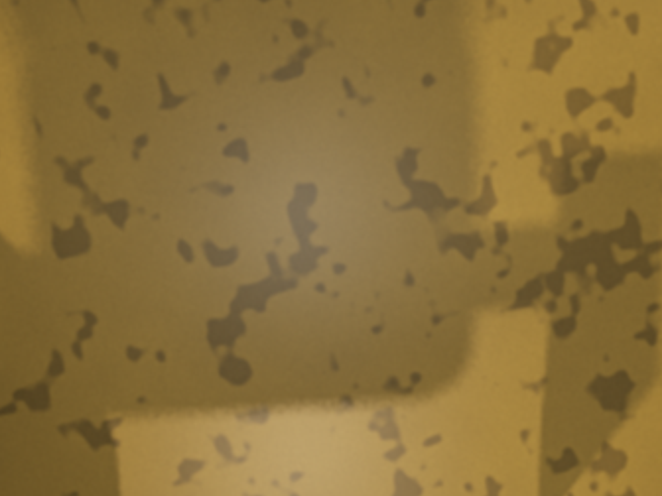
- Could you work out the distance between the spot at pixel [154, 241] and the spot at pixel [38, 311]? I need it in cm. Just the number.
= 2.7
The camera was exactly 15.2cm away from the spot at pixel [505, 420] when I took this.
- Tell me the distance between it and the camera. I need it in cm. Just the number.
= 15.2
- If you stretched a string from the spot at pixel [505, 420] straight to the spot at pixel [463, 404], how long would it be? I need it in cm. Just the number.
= 0.9
